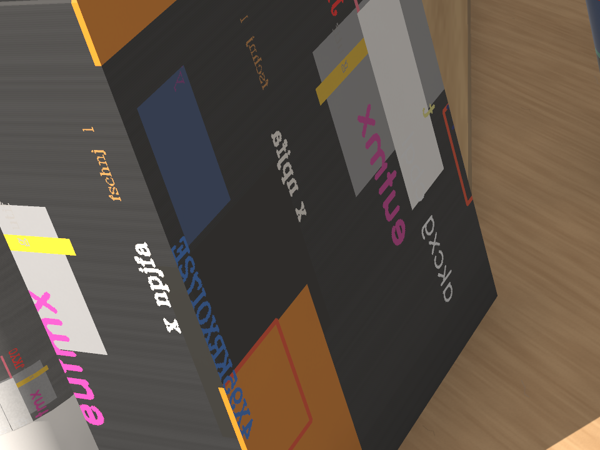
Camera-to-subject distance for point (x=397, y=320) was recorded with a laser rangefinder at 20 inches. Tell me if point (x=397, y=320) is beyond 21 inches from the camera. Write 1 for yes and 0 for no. 0
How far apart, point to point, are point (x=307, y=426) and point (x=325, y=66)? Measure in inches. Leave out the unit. 4
